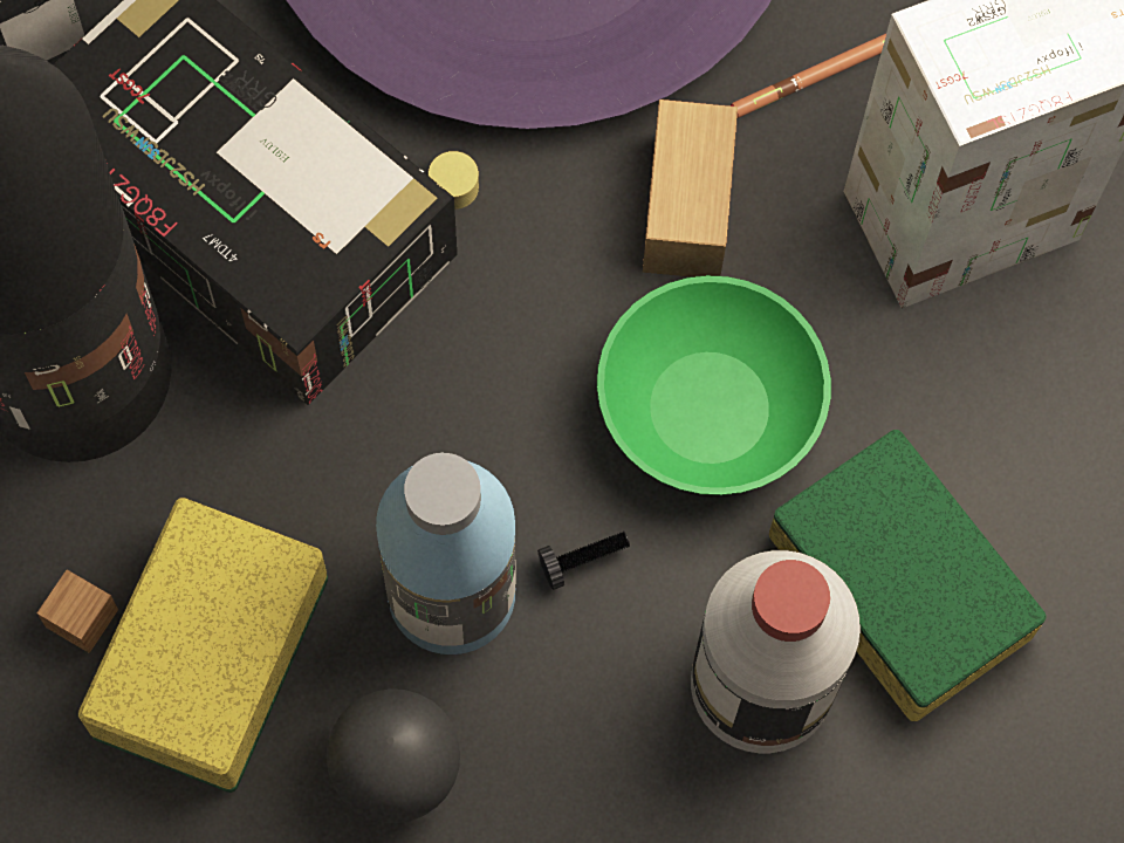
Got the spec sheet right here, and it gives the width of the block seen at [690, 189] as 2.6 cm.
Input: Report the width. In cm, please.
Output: 2.6
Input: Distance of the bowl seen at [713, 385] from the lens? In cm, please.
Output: 87.5
